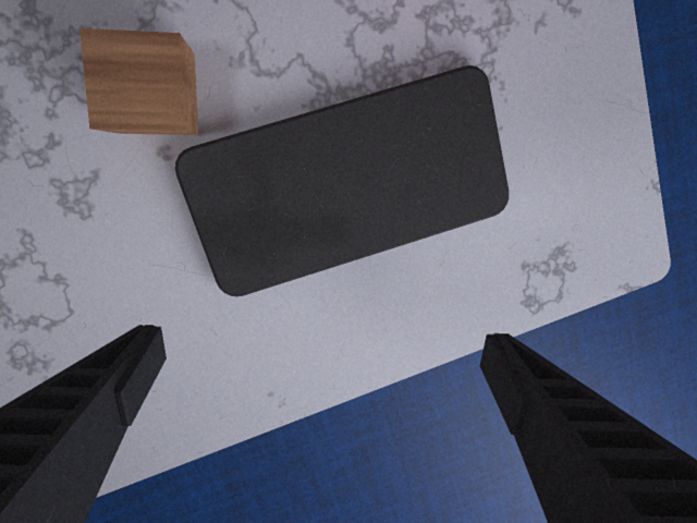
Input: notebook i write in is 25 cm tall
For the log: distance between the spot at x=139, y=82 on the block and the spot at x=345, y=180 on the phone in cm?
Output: They're about 9.9 centimetres apart.
